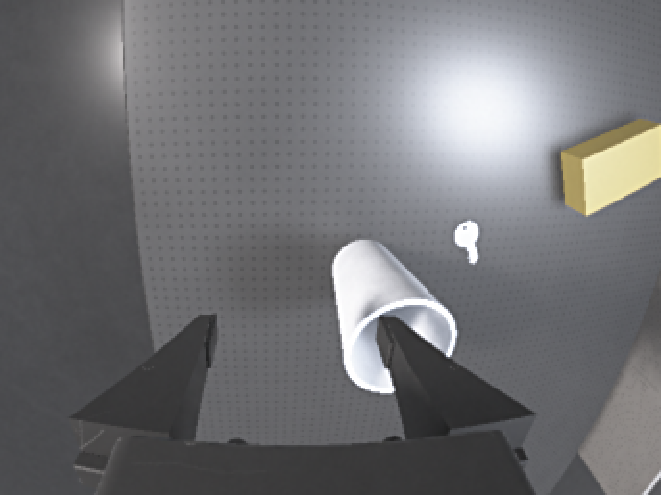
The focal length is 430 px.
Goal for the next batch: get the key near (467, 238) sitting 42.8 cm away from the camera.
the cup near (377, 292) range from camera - 24.9 cm
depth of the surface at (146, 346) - 117.3 cm
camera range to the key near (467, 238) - 34.8 cm
